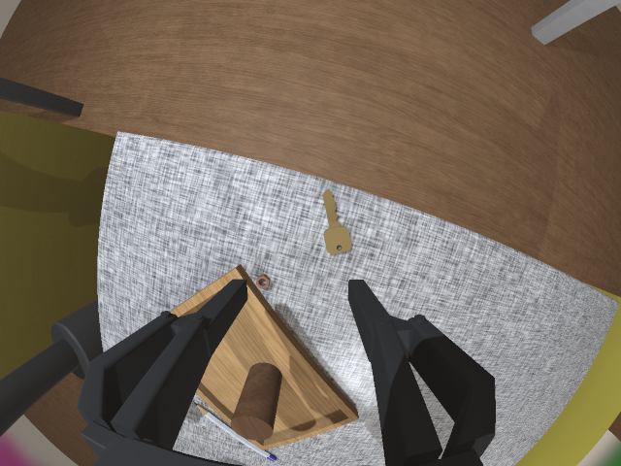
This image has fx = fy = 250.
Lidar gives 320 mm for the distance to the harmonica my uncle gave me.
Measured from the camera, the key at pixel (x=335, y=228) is 183 mm away.
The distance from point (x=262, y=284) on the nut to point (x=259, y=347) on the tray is 59 mm.
